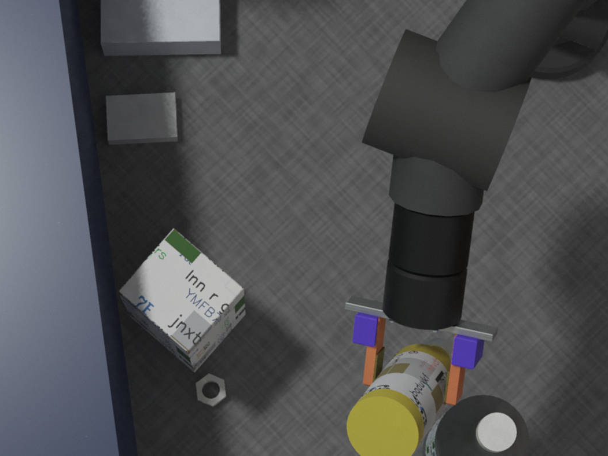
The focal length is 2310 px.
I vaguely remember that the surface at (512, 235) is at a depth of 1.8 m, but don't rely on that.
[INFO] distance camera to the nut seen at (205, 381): 2.09 m
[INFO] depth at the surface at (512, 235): 2.13 m
